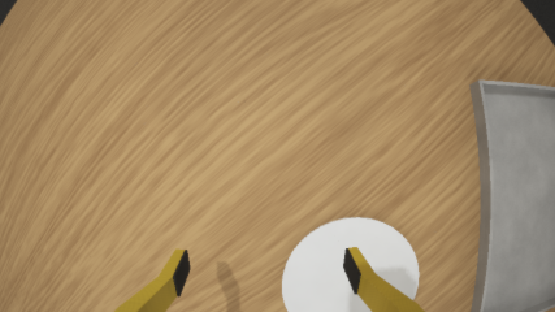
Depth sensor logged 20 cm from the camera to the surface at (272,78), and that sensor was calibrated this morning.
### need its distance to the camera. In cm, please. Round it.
20 cm

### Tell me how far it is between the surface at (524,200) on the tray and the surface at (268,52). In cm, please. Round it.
24 cm

